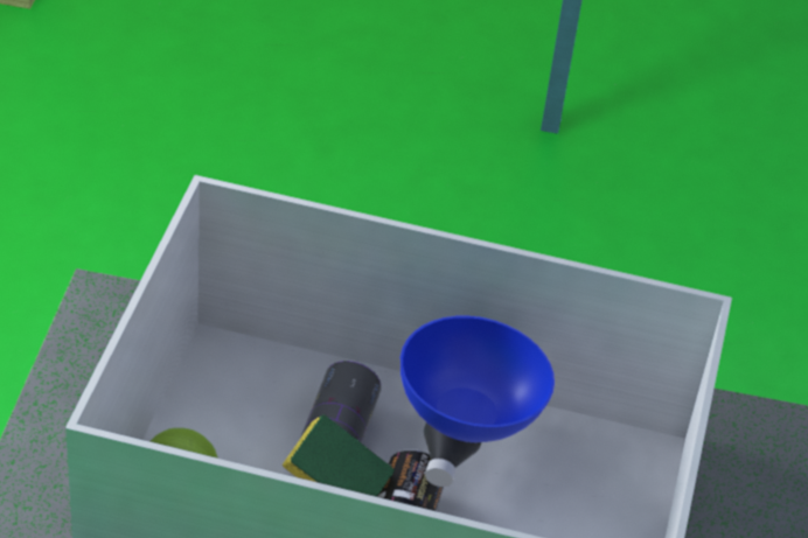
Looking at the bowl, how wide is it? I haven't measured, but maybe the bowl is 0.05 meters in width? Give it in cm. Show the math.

Depth ≈ 208.3 cm
Edge pixels: (402, 379), (554, 379)
Span in the image = 554 − 402 = 152 px
Focal length ≈ 1980 px
Real span = depth × span in the image / focal length = 208.3 × 152 / 1980 = 16.0 cm
